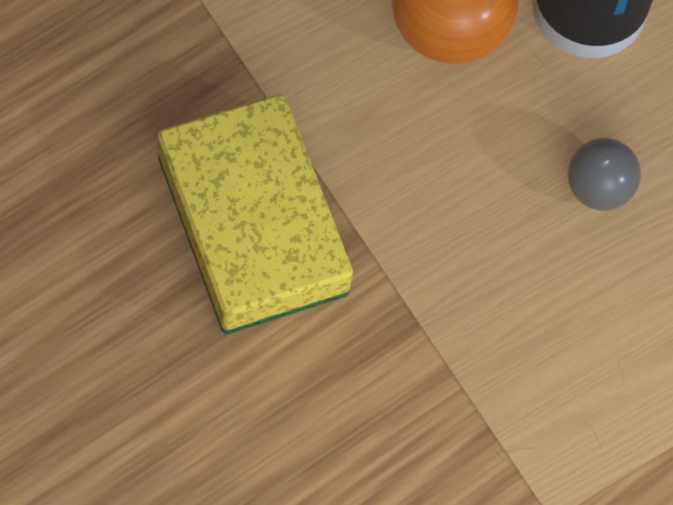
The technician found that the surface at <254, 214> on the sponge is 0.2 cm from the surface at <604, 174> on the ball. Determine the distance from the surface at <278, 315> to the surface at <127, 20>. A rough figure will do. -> Approximately 0.2 m
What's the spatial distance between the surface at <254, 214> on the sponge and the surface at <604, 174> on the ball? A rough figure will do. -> I think there's been a mix-up: it looks like 0.2 m, not 0.2 cm.
